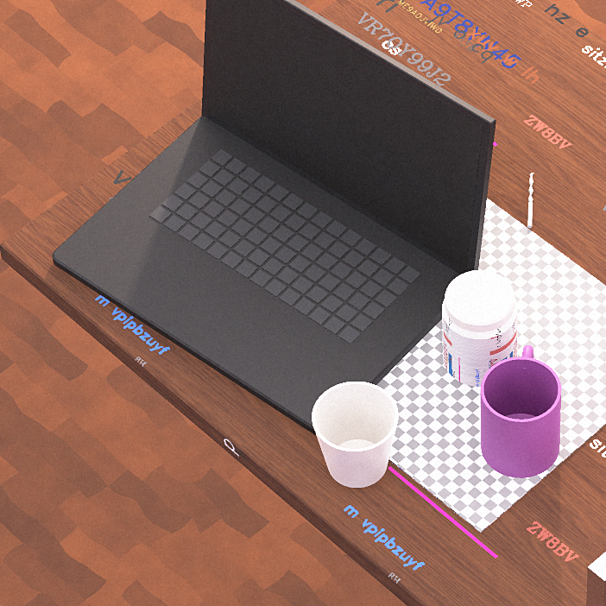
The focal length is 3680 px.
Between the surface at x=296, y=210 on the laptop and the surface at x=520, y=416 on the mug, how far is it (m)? about 0.34 metres
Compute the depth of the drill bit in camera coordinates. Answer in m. about 3.73 metres
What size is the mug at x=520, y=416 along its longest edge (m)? about 0.12 metres
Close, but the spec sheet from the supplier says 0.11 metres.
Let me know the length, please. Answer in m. 0.11 metres
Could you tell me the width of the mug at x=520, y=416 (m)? about 0.07 metres
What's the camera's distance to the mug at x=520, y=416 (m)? about 3.37 metres
